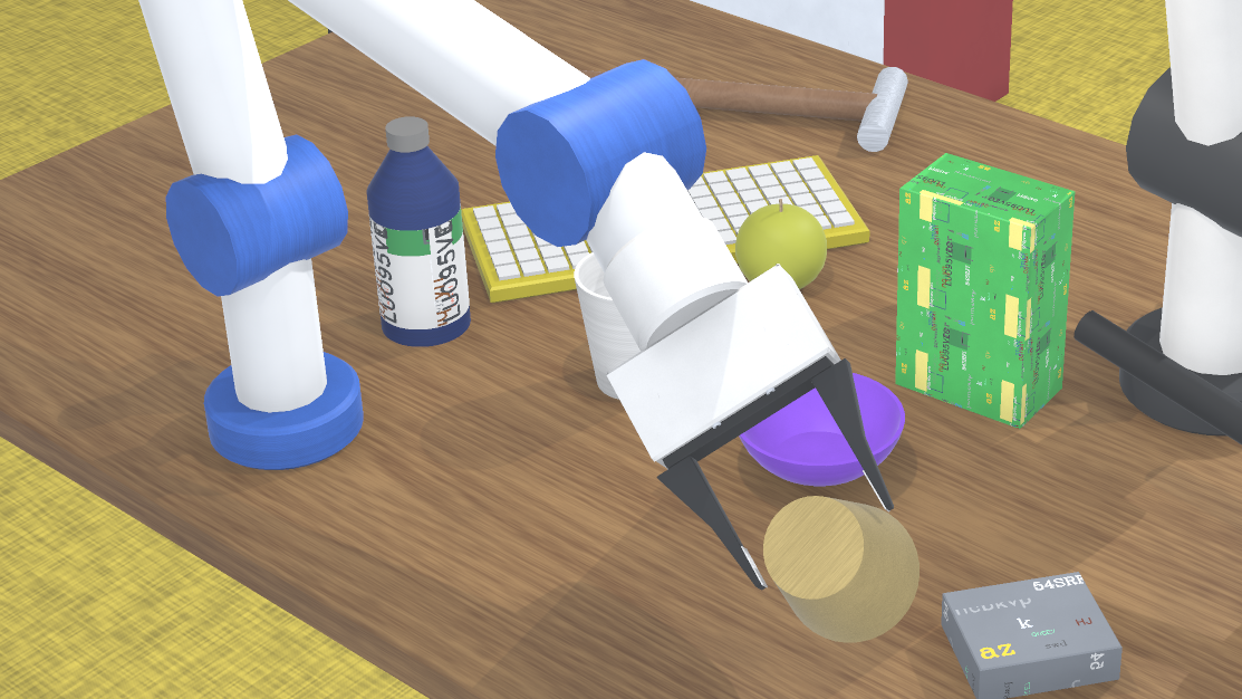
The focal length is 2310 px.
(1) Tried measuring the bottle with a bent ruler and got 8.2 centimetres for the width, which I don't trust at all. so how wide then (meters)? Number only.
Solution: 0.065
